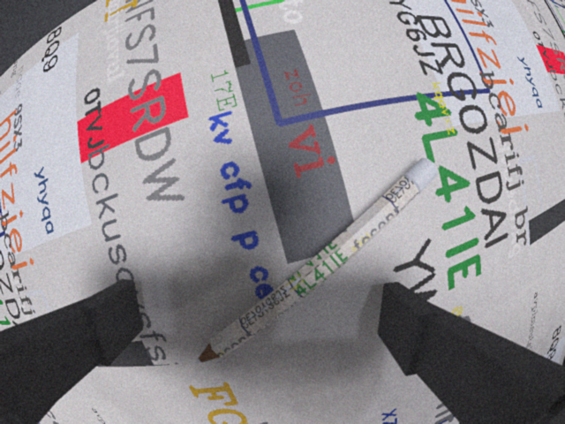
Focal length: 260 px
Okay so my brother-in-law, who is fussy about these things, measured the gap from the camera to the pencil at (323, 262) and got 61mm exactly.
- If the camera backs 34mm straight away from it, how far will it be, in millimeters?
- 95mm.
